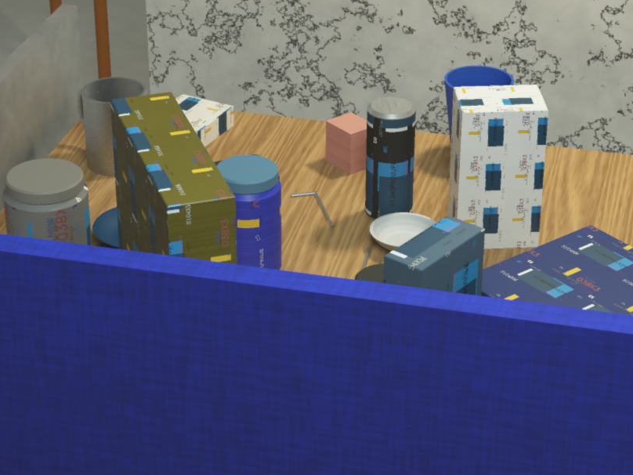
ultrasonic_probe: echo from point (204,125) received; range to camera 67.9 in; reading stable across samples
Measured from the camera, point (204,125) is 67.9 in away.
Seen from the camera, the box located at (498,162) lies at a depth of 59.5 in.
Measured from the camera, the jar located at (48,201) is 57.8 in away.
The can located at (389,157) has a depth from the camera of 61.4 in.
